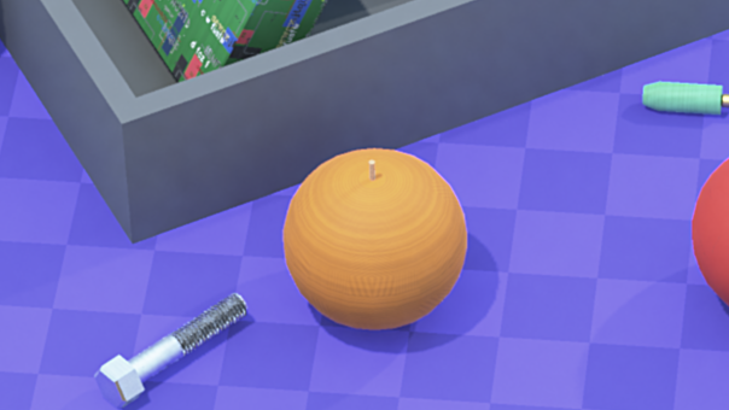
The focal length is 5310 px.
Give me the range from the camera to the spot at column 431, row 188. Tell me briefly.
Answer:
Roughly 230 cm from the viewpoint.
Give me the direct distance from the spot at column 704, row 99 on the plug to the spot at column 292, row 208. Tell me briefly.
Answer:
I'd say 22 cm.
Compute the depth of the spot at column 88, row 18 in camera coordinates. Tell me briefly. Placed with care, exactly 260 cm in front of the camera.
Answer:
From what you told me, 260 cm.
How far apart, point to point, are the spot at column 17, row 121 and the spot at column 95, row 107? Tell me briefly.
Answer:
It comes to 9 cm.
